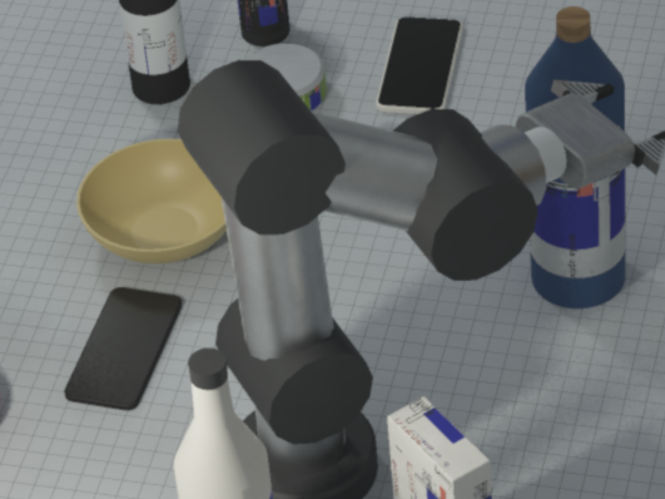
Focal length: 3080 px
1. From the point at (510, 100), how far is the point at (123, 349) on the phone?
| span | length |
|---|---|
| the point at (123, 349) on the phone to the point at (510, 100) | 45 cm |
45 cm.
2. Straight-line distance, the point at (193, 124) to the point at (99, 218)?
Approx. 47 cm.
